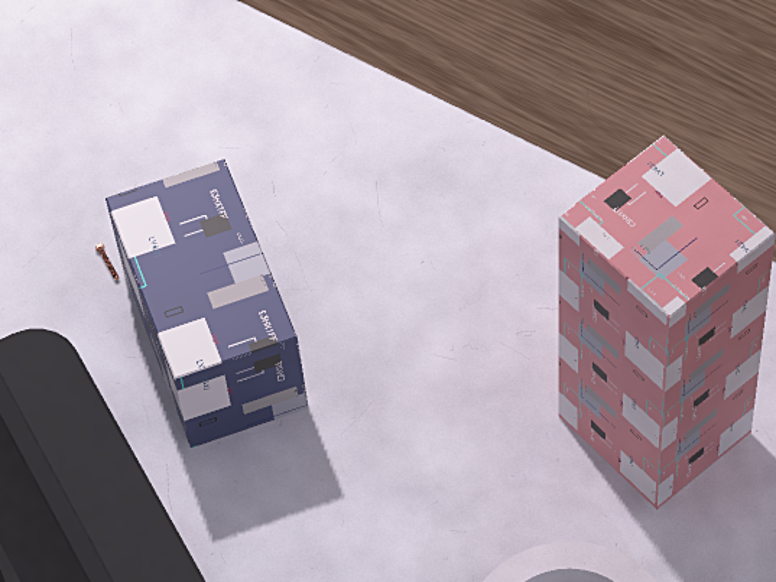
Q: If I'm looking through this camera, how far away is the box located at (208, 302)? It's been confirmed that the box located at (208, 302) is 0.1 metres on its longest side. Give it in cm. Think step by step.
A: Physical size ≈ 10.0 cm, as given
Opposite edges: (163, 179), (256, 425)
Size in the image = √((256 − 163)² + (425 − 179)²) = 263 px
Focal length ≈ 2900 px
Distance = focal length × physical size / size in the image = 2900 × 10.0 / 263 = 110.3 cm
